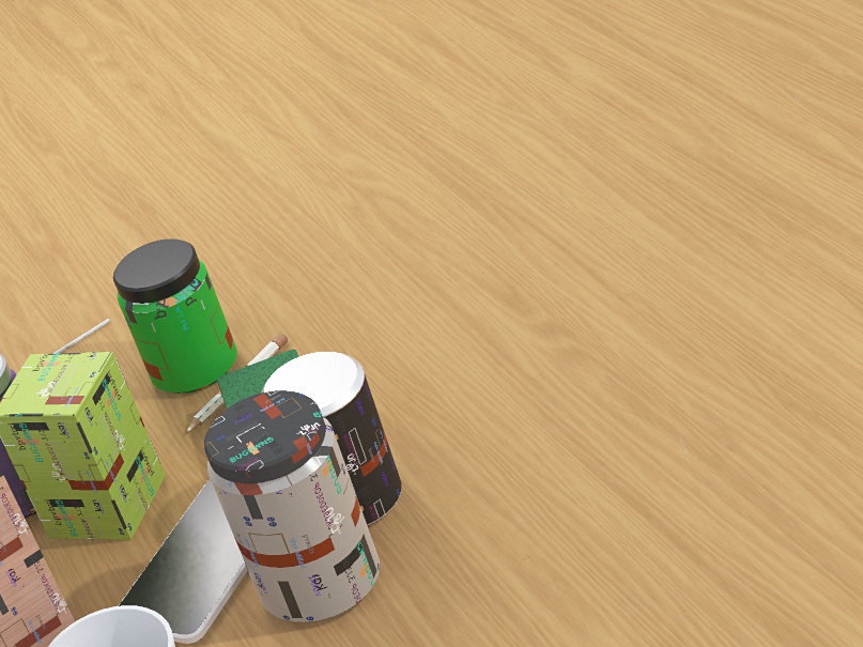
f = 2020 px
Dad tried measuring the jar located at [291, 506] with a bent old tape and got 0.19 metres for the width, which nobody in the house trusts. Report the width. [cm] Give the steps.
Depth ≈ 131.1 cm
Edge pixels: (231, 528), (352, 485)
Size in the image = √((352 - 231)² + (528 - 485)²) = 128 px
Physical size = depth · size in the image / focal length = 131.1 · 128 / 2020 = 8.3 cm
